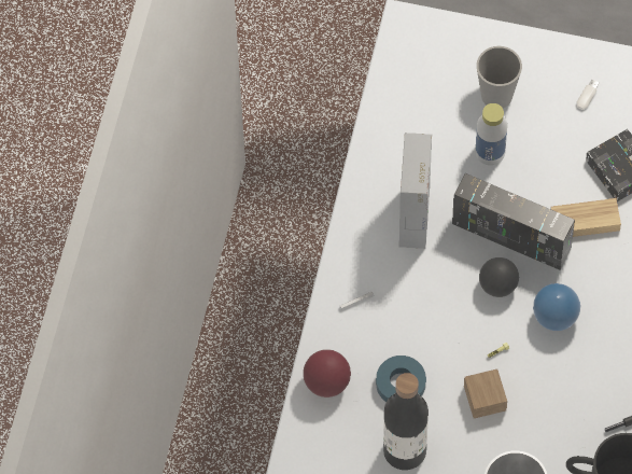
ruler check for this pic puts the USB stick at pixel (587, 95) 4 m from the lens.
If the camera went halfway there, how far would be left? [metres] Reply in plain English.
That would be 2 m.
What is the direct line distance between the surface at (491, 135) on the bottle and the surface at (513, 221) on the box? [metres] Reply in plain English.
Between the surface at (491, 135) on the bottle and the surface at (513, 221) on the box, the distance is 0.12 m.
